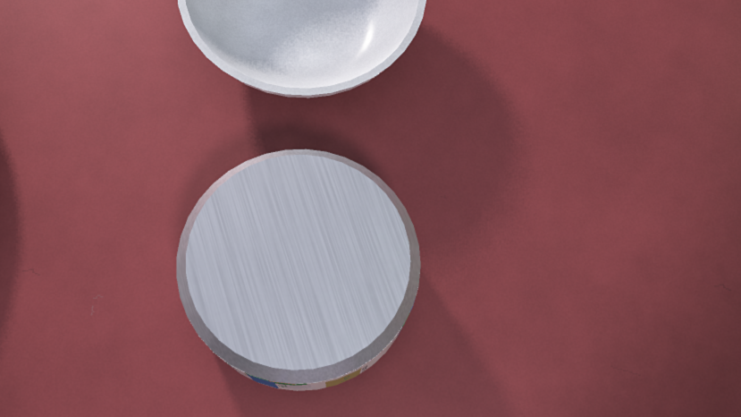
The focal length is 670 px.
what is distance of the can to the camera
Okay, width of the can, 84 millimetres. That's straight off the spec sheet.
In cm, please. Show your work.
True size ~ 8.4 cm (from the question)
Edge pixels: (190, 214), (405, 321)
Size in pixels = sqrt((405 - 190)**2 + (321 - 214)**2) = 240 px
Distance from the camera = focal length * true size / size in pixels = 670 * 8.4 / 240 = 23.4 cm
